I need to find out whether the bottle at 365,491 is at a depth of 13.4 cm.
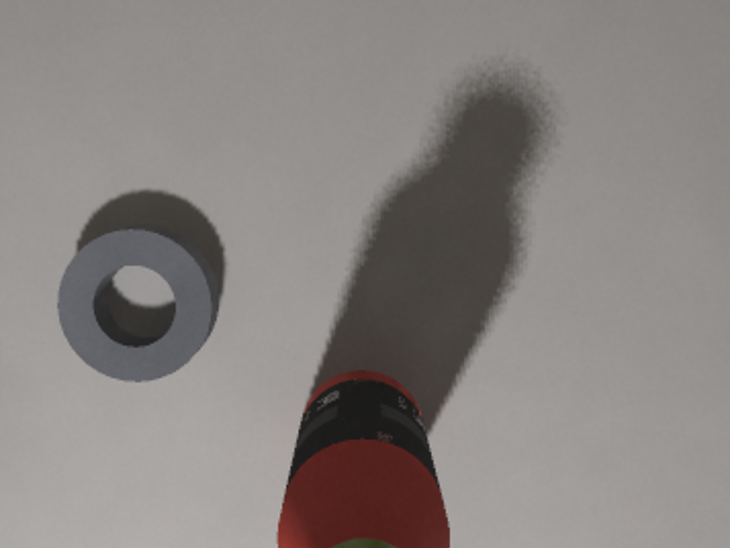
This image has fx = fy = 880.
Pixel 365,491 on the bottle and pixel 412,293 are 12.8 cm apart.
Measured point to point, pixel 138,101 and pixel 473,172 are 13.6 cm apart.
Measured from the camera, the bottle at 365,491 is 24.1 cm away.
